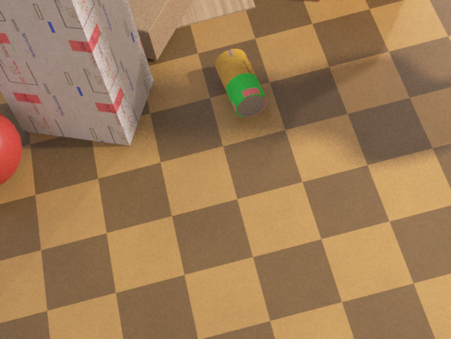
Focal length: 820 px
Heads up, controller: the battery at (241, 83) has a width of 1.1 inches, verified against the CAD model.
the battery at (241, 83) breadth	1.1 inches.
